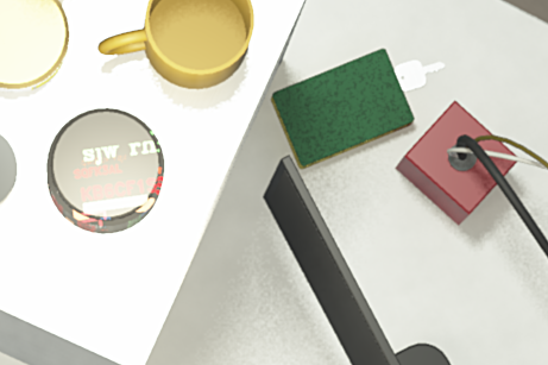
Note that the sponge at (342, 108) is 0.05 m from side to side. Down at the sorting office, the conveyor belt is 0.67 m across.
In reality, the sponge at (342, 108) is 0.05 m wide.
